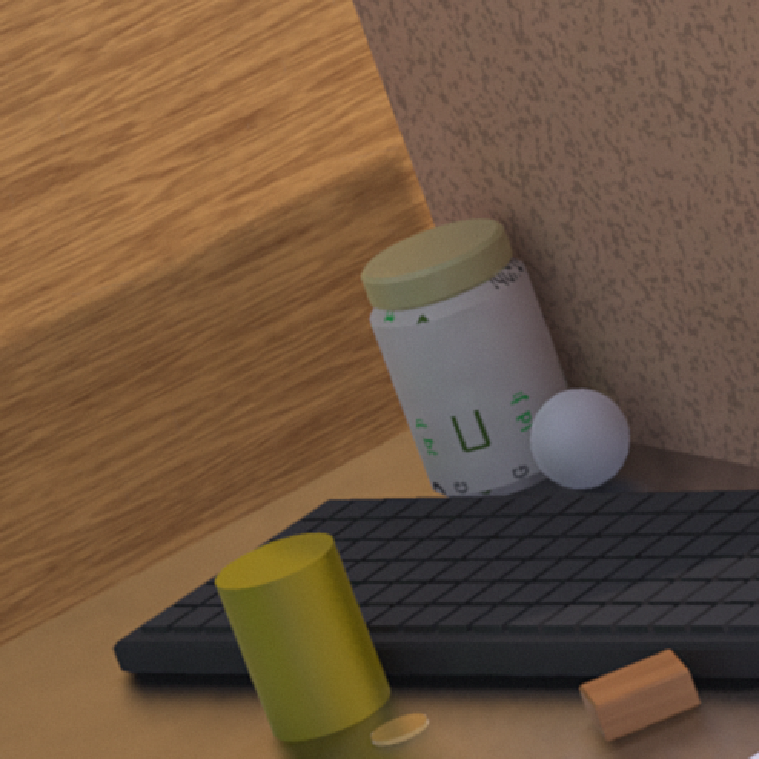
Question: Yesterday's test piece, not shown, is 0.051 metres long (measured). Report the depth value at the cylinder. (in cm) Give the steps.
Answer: Actual size: about 7.6 cm
Opposite edges: (267, 544), (339, 730)
Size in the image = sqrt((339 - 267)^2 + (730 - 544)^2) = 199 px
Focal length: about 5870 px
Depth = focal length * actual size / size in the image = 5870 * 7.6 / 199 = 224.2 cm
